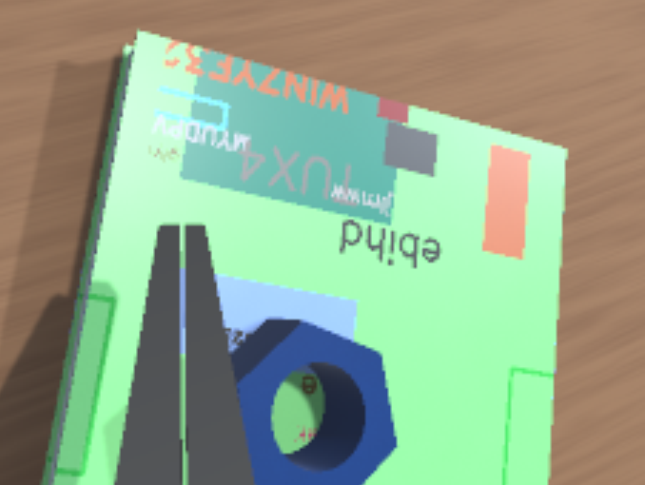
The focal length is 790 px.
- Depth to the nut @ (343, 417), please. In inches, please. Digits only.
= 8.2
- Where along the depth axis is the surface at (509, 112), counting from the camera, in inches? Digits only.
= 10.7
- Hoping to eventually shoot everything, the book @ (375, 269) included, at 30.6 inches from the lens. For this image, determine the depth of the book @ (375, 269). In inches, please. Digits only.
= 9
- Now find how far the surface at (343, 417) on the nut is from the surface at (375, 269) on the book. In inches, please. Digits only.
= 1.7
